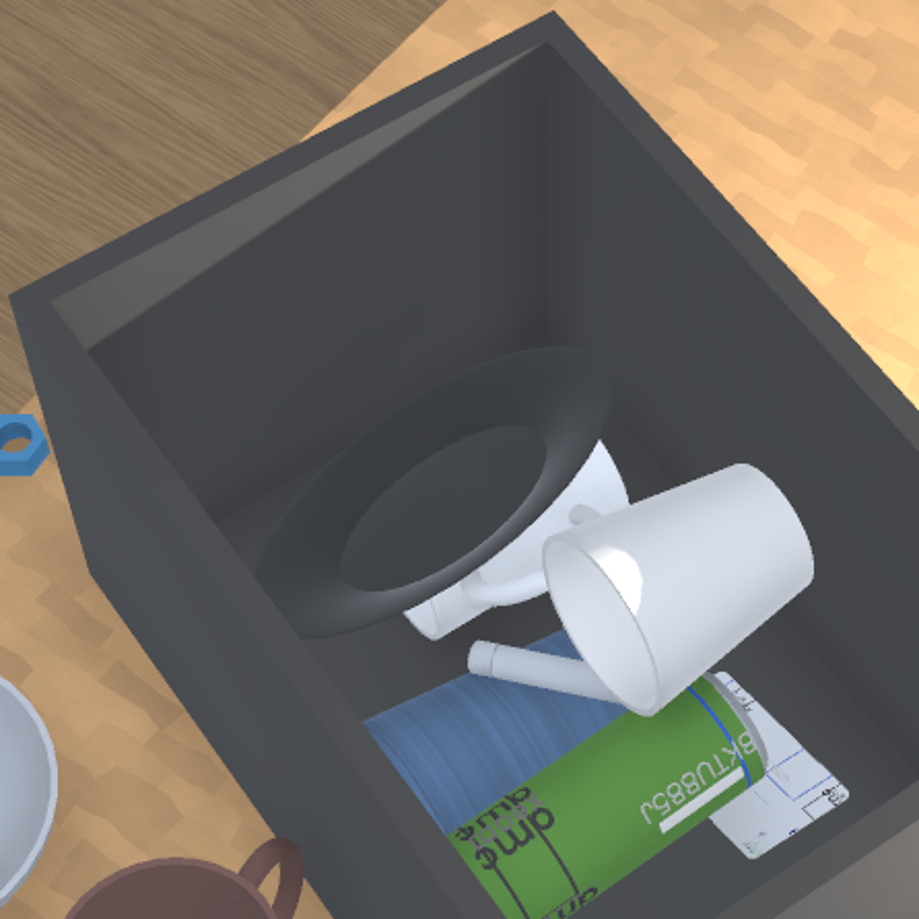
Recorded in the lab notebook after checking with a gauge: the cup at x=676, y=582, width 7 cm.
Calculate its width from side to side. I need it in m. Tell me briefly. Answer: 0.07 metres
